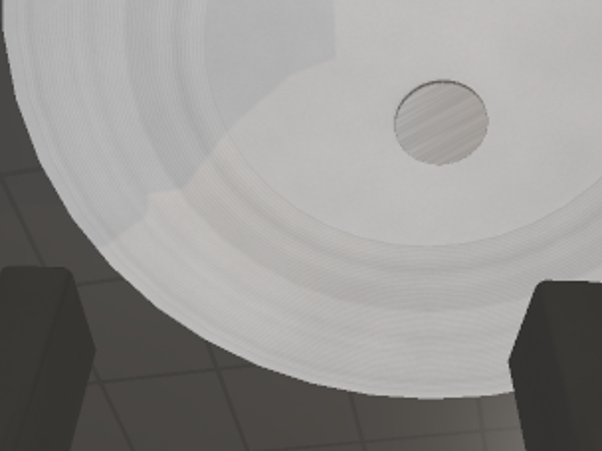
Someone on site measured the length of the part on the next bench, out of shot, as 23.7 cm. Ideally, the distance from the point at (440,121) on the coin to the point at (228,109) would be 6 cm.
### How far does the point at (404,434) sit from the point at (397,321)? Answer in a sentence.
Going straight from the point at (397,321) to the point at (404,434) covers 6.7 cm.

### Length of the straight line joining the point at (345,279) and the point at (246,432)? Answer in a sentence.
The 3D distance between the point at (345,279) and the point at (246,432) comes to 8.8 cm.

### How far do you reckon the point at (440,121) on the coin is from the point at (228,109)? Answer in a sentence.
The distance from the point at (440,121) on the coin to the point at (228,109) is 5.7 cm.

